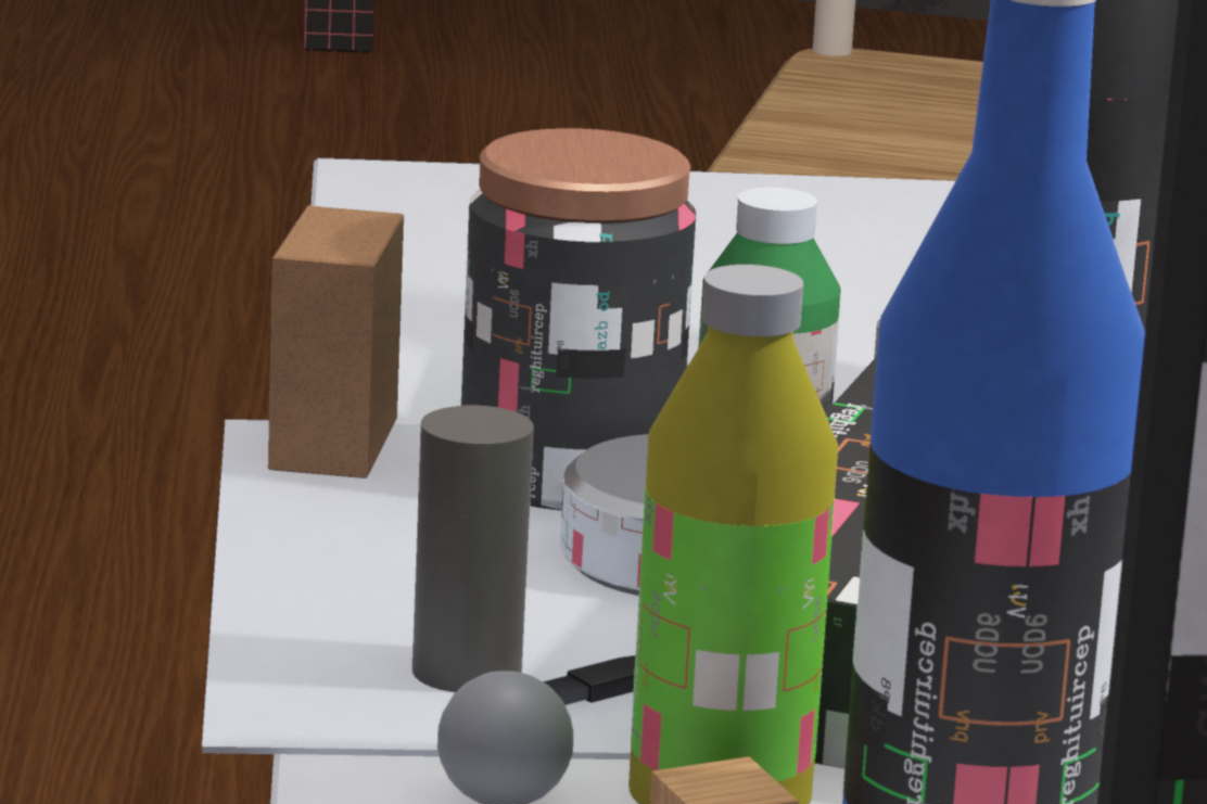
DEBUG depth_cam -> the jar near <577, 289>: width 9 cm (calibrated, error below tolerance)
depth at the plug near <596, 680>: 140.8 cm
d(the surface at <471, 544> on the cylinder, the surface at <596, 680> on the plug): 6.8 cm
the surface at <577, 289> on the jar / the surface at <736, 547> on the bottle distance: 28.8 cm
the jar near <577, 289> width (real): 9 cm
